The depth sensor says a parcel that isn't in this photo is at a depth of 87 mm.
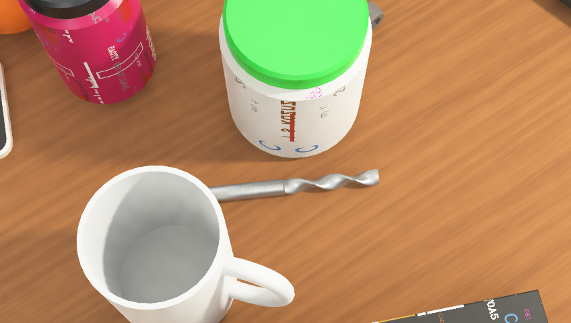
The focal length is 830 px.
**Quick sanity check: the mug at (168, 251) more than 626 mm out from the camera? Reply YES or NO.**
NO

